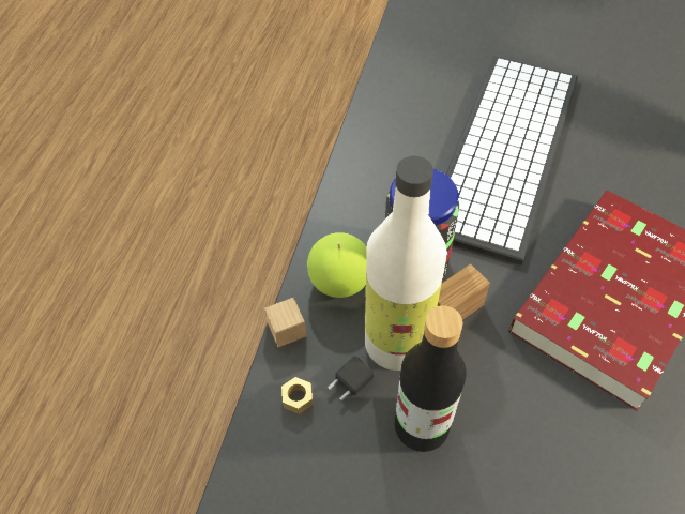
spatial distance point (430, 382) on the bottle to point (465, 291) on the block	202 mm
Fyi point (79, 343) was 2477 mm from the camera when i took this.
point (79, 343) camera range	2477 mm
